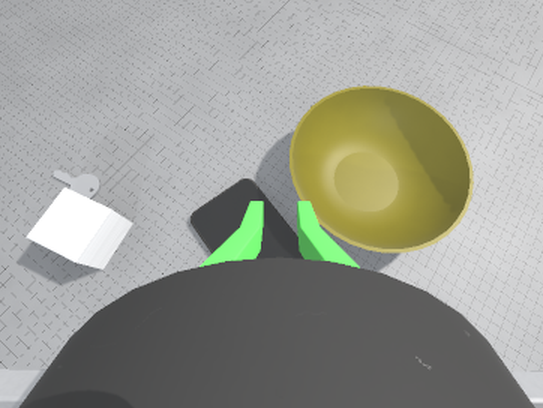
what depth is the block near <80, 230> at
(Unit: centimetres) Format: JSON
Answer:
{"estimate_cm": 25.8}
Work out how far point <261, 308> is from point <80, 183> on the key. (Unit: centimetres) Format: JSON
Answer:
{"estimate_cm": 33.4}
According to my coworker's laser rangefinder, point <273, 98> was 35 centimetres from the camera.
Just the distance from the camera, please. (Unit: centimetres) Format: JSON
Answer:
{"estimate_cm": 35}
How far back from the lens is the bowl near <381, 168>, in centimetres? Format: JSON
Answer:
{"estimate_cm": 31.9}
